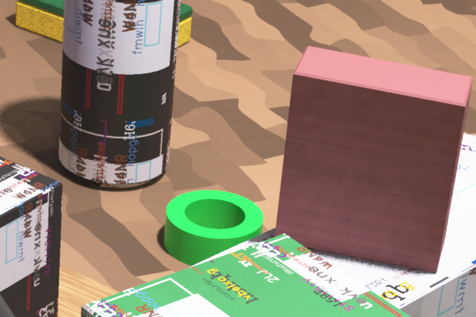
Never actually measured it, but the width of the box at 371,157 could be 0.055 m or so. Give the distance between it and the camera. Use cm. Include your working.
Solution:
Physical span ≈ 6.5 cm
Edge pixels: (285, 143), (455, 175)
Span in pixels = √((455 − 285)² + (175 − 143)²) = 173 px
Focal length ≈ 1710 px
Depth = focal length × physical span / span in pixels = 1710 × 6.5 / 173 = 64.2 cm
